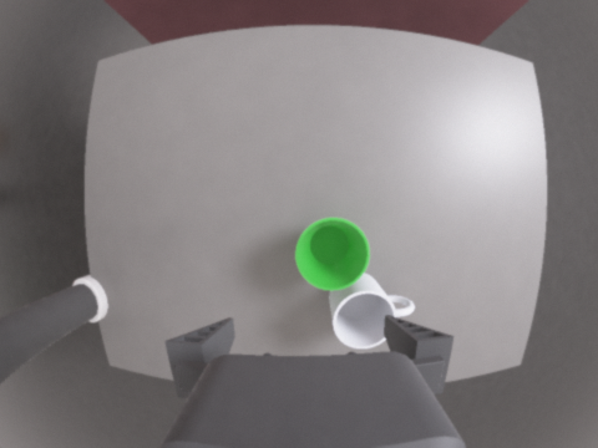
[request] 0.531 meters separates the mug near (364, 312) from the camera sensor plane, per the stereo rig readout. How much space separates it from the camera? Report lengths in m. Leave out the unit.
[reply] 0.531
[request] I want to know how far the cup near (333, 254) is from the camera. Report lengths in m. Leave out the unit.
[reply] 0.524
